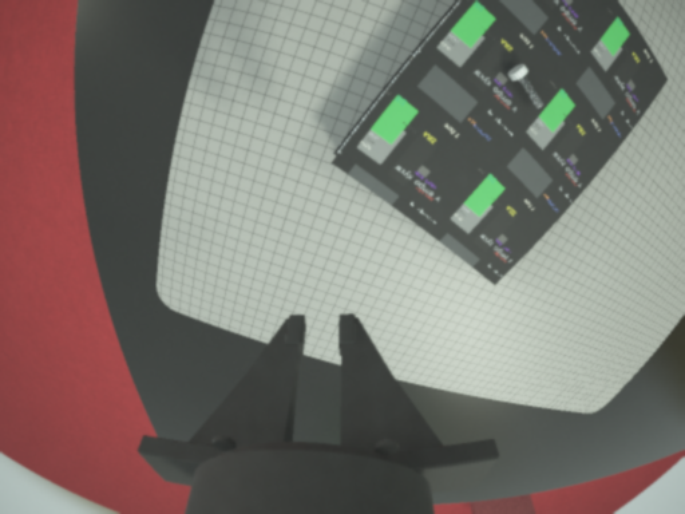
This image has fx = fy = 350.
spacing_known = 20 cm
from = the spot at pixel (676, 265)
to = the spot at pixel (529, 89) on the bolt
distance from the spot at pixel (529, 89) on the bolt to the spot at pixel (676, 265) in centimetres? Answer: 20 centimeters
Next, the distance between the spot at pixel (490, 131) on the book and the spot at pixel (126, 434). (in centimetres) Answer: 201 centimeters
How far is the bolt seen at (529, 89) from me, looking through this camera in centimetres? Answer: 11.3 centimeters
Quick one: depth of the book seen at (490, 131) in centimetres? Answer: 12.8 centimeters
